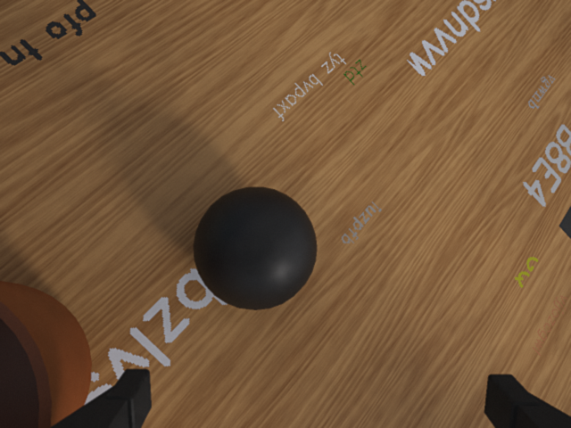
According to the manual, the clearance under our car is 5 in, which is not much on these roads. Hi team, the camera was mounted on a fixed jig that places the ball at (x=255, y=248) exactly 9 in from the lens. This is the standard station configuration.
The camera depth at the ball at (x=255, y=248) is 9 in.
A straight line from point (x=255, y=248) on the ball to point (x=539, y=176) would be 13 in long.
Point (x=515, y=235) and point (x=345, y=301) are 8 in apart.
